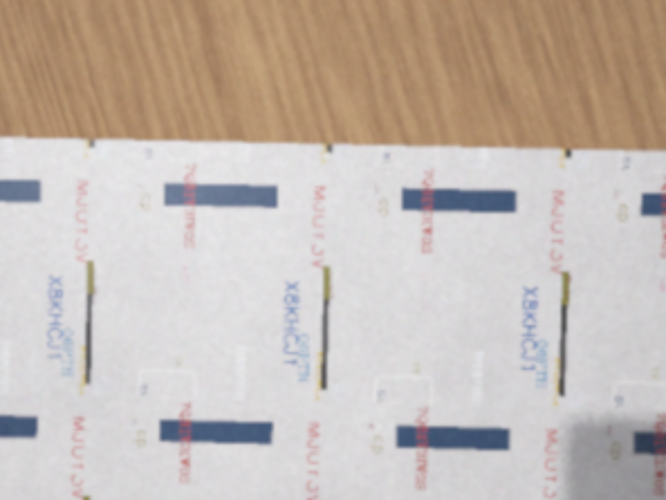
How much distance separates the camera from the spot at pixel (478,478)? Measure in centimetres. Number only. 29
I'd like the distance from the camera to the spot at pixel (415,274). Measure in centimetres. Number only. 29
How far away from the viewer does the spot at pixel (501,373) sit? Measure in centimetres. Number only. 29
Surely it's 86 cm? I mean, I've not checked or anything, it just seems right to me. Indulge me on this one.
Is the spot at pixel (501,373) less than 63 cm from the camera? Yes
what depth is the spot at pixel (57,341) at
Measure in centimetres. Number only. 28
